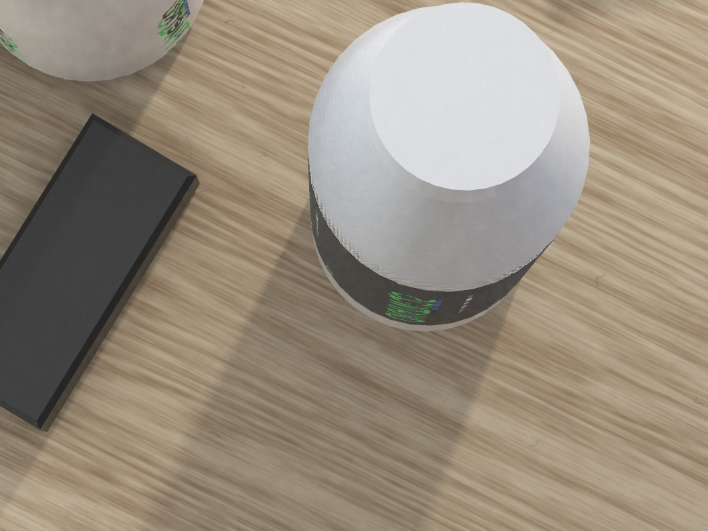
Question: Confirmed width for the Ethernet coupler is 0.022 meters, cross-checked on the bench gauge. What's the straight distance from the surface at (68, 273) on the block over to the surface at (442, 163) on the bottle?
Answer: roughly 0.142 meters

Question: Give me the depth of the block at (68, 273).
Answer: roughly 0.441 meters

